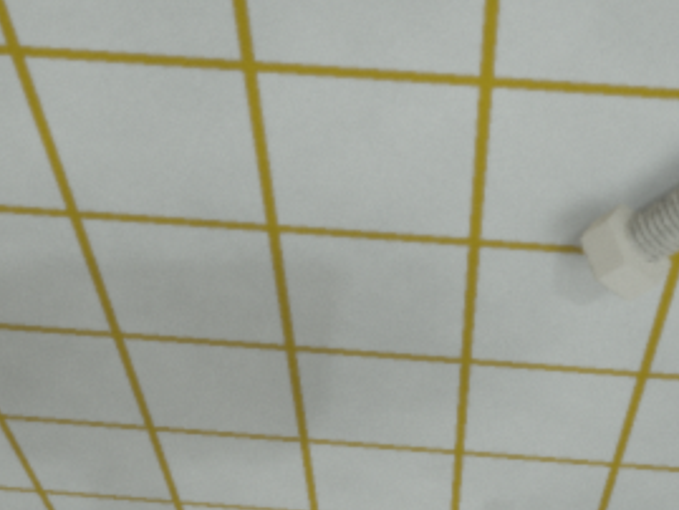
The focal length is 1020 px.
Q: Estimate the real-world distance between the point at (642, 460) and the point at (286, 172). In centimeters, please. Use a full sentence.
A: The 3D distance between the point at (642, 460) and the point at (286, 172) comes to 10.3 cm.
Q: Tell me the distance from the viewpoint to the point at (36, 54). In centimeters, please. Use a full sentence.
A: The camera sees the point at (36, 54) at a depth of 15 cm.
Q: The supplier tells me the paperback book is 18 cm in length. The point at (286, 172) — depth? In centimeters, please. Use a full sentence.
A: The camera sees the point at (286, 172) at a depth of 16.1 cm.
